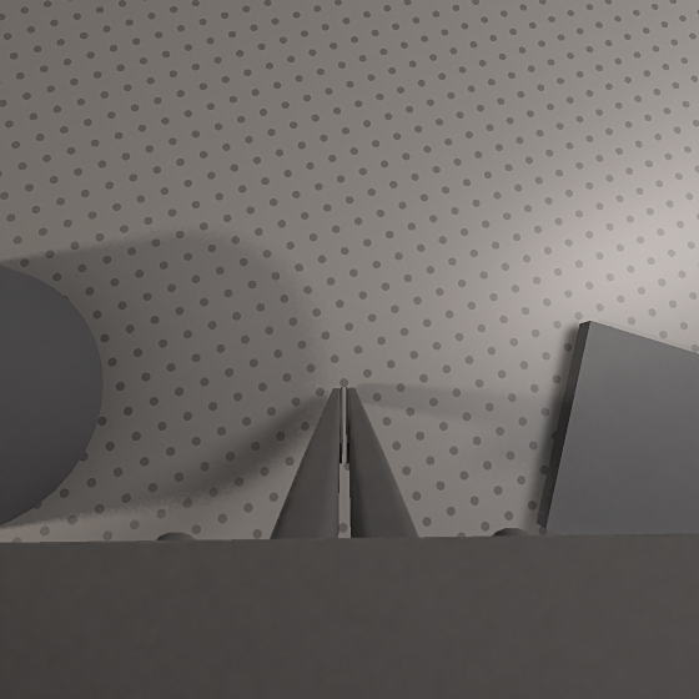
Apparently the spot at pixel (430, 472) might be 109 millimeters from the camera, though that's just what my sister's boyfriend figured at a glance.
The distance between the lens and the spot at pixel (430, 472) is 119 millimeters.
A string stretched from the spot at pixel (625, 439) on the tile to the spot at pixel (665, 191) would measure 104 millimeters.
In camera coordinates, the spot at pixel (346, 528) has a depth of 116 millimeters.
